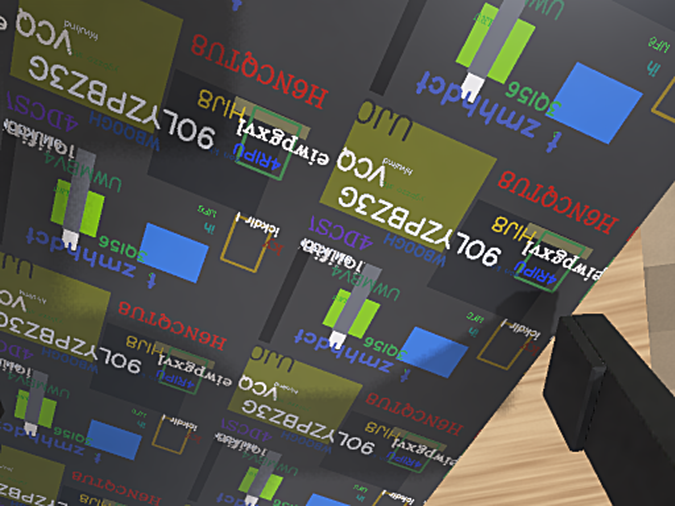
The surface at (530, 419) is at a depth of 0.16 m.
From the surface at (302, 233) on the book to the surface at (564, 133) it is 0.05 m.
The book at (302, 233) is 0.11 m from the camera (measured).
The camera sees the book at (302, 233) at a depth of 0.11 m.
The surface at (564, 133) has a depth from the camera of 0.1 m.
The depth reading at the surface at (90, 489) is 0.15 m.
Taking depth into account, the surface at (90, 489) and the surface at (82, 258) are 0.07 m apart.
